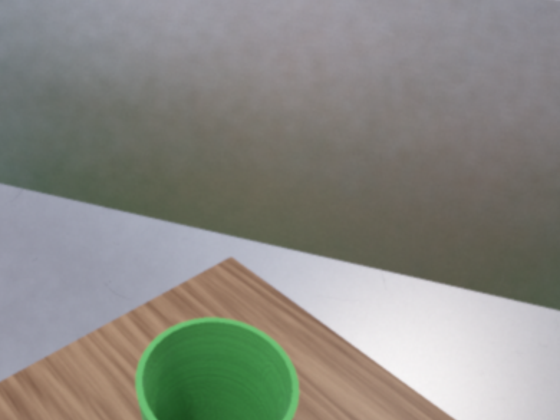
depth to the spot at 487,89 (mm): 629
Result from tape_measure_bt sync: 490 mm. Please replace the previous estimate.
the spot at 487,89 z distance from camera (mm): 490
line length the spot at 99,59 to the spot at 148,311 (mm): 349
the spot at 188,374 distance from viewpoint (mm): 193
